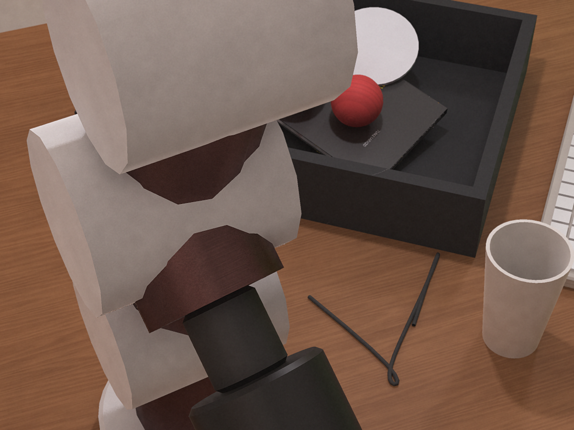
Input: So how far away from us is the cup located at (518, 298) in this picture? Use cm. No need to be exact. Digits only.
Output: 86
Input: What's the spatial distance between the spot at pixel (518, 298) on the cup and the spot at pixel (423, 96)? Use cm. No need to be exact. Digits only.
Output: 32
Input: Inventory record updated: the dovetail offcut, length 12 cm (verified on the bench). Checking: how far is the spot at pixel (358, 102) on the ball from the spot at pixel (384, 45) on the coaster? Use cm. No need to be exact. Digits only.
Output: 11
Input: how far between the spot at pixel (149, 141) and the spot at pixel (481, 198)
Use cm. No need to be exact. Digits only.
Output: 52
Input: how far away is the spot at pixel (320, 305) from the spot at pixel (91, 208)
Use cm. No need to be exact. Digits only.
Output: 45
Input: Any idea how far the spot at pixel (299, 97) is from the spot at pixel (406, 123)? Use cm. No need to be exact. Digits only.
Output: 59
